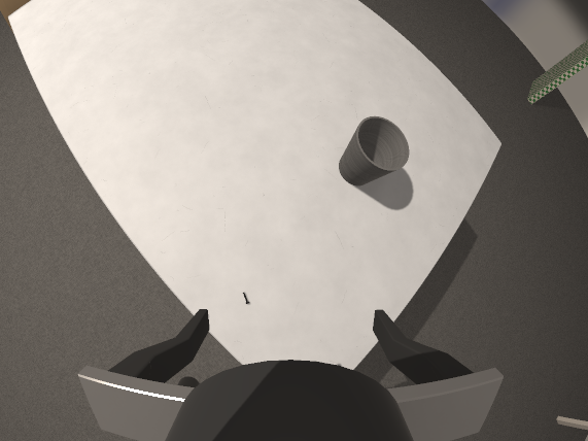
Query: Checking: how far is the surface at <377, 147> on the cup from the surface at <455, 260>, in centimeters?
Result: 128.4 centimeters
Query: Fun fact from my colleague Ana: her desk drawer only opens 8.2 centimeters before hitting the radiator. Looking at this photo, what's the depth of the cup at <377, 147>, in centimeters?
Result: 45.5 centimeters
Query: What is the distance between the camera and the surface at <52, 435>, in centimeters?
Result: 74.3 centimeters
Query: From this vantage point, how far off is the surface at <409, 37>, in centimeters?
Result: 183.7 centimeters
